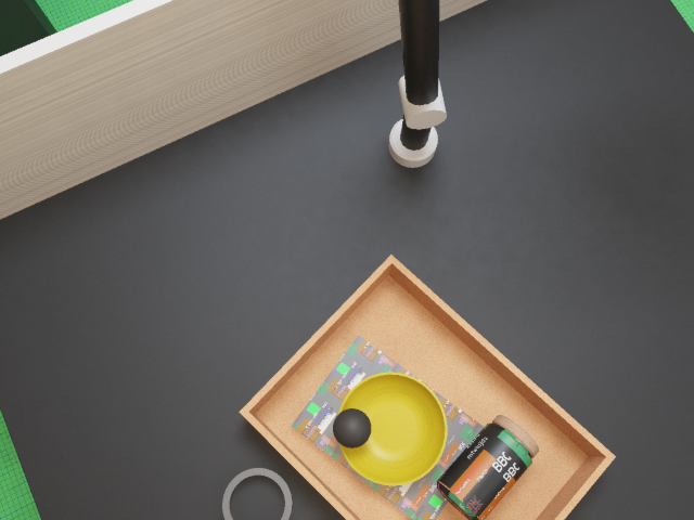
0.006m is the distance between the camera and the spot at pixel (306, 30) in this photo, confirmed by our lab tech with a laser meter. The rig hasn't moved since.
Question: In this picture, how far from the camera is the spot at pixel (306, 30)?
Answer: 0.006m can't be right. It looks like about 1.017m.

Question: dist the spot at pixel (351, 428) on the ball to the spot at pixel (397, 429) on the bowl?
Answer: Around 0.09m.

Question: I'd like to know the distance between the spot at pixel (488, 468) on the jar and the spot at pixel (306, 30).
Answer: Around 0.653m.

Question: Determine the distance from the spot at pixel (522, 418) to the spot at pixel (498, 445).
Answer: Around 0.104m.

